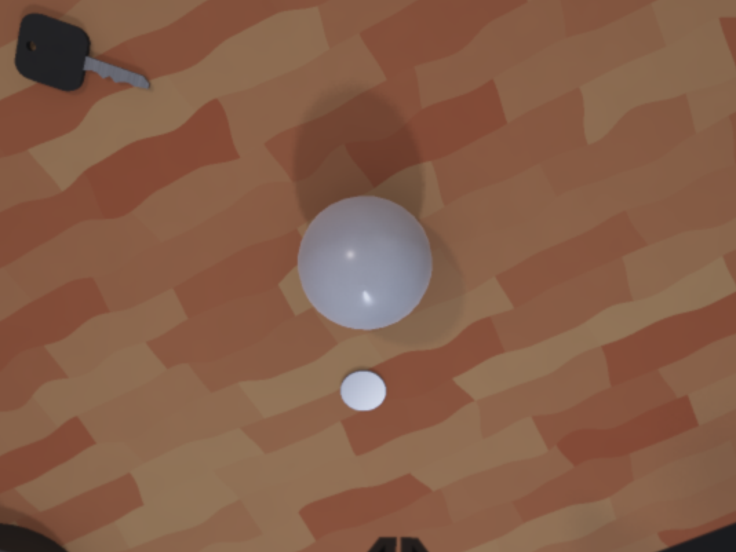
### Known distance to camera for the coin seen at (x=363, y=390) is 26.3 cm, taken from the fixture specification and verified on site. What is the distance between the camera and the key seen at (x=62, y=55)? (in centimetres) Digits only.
21.8

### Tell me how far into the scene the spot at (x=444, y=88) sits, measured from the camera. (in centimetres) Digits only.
22

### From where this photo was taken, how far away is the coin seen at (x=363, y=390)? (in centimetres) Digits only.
26.3

